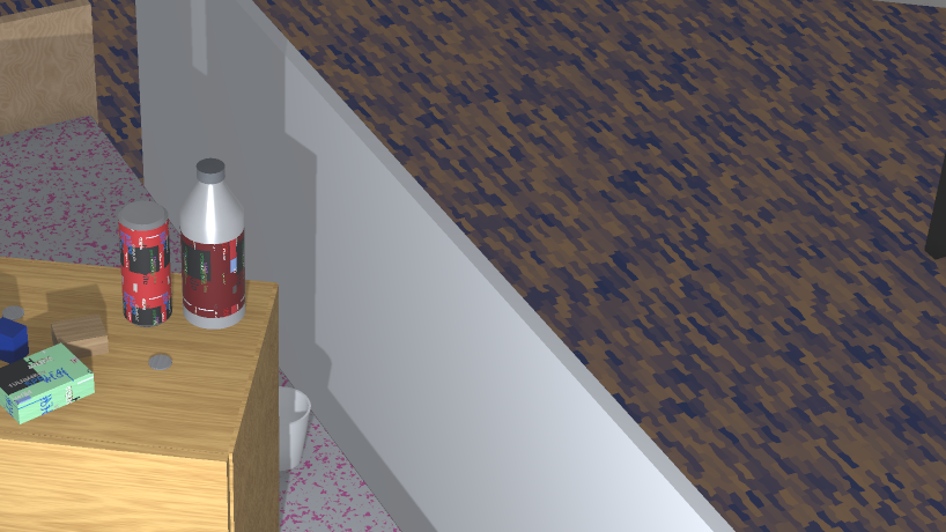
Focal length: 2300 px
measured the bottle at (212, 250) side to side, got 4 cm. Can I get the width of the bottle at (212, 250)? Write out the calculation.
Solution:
Physical size ≈ 4.0 cm (from the question)
So the width is 4.0 cm.
